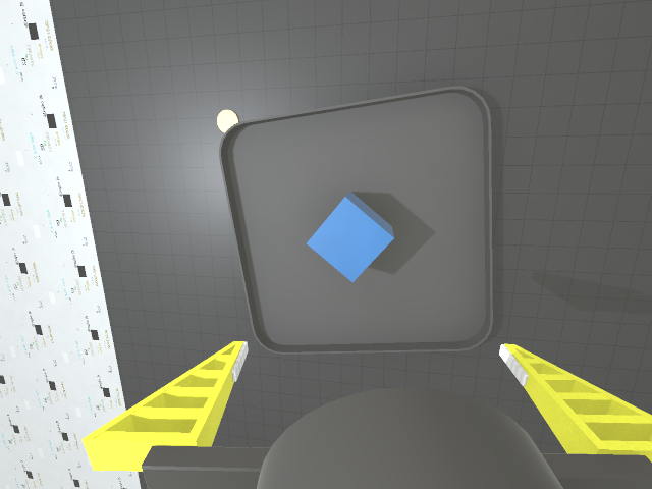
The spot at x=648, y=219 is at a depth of 27.8 cm.
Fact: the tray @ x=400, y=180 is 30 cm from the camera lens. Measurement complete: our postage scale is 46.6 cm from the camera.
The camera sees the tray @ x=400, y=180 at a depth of 30 cm.
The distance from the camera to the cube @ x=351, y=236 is 26.6 cm.
